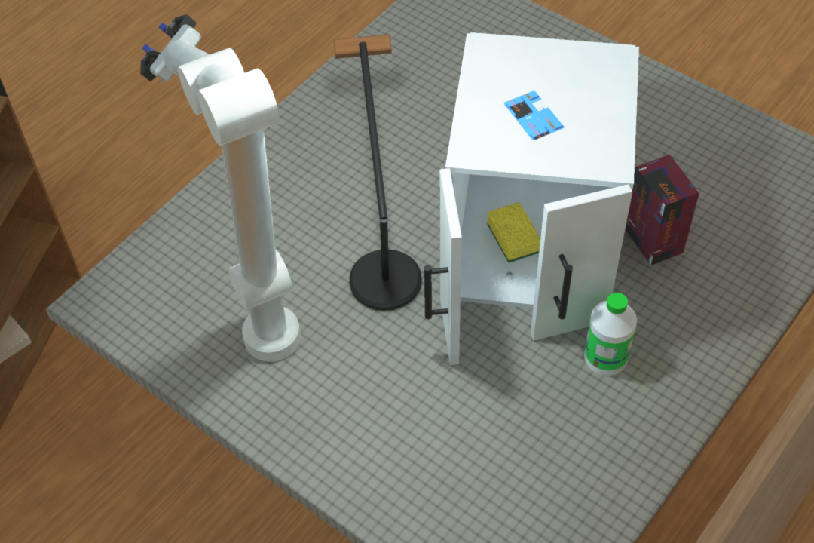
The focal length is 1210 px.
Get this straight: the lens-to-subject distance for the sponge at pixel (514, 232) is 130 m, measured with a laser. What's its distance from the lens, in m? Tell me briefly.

That 130 m doesn't fit this picture. I'd estimate 2 m.

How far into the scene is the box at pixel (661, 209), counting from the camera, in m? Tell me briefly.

That's 1.9 m.

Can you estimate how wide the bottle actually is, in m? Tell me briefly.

Maybe 0.07 m.

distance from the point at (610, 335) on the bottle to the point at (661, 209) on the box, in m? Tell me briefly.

Around 0.24 m.

